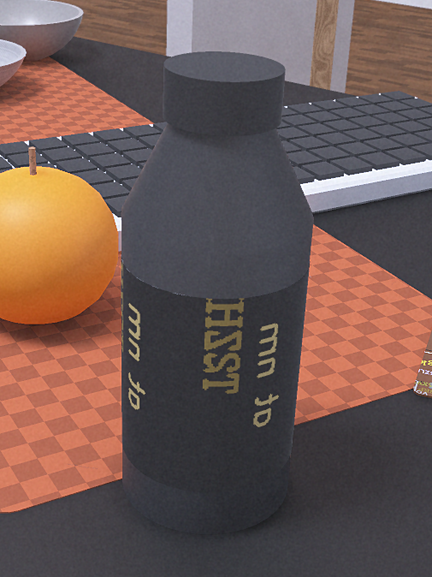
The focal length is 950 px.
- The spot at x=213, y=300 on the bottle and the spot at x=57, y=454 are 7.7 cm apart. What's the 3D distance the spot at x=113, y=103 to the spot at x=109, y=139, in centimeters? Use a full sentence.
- Going straight from the spot at x=113, y=103 to the spot at x=109, y=139 covers 10.5 cm.
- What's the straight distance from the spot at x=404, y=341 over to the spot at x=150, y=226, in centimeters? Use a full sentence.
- The distance from the spot at x=404, y=341 to the spot at x=150, y=226 is 13.7 cm.
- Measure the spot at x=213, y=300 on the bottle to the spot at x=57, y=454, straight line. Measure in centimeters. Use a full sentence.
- The Euclidean distance from the spot at x=213, y=300 on the bottle to the spot at x=57, y=454 measures 7.7 cm.
